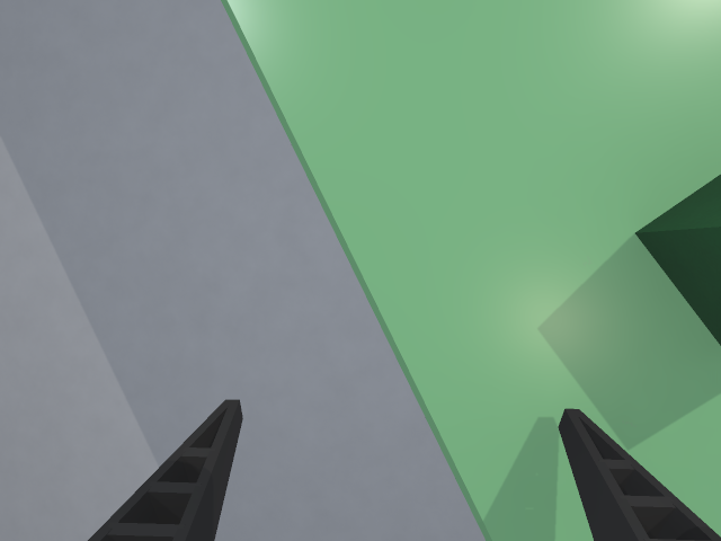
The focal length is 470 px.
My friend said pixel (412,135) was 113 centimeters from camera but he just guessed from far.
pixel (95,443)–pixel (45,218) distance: 51 centimeters
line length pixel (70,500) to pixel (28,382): 28 centimeters
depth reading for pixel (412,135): 13 centimeters
